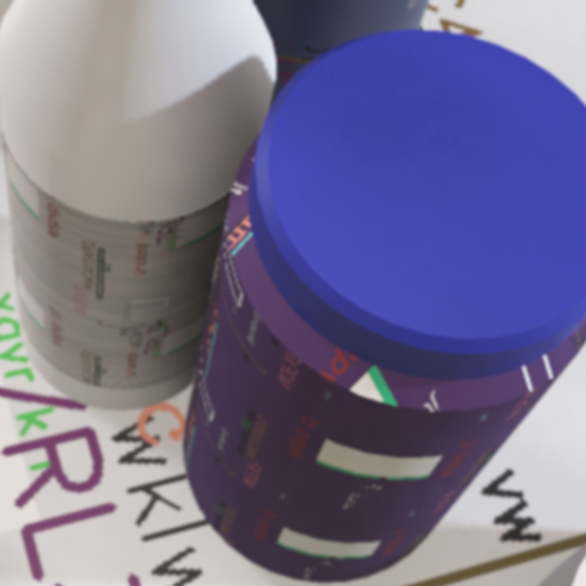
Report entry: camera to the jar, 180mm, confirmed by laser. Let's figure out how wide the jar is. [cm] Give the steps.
Depth = 18.0 cm (given)
Edge pixels: (225, 227), (548, 389)
Size in the image = sqrt((548 - 225)^2 + (389 - 227)^2) = 361 px
Focal length: about 1260 px
Actual size = depth * size in the image / focal length = 18.0 * 361 / 1260 = 5.2 cm
